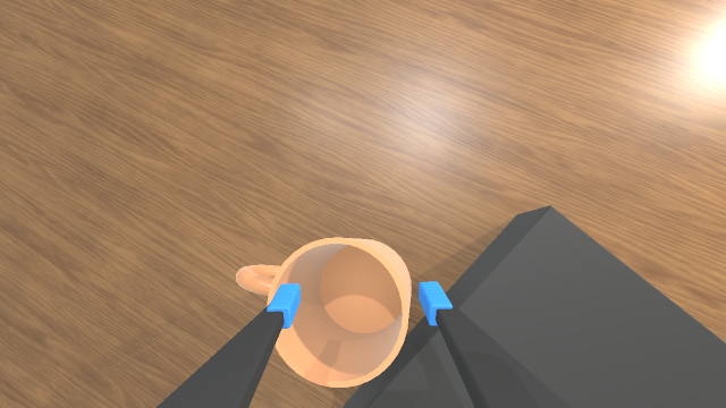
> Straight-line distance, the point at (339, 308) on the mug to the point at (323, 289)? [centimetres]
1.9 cm.
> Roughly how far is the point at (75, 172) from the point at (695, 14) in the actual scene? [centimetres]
51.7 cm.
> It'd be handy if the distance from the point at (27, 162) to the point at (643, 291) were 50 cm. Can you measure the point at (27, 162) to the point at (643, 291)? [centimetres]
49.1 cm.
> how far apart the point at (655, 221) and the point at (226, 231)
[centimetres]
31.5 cm.
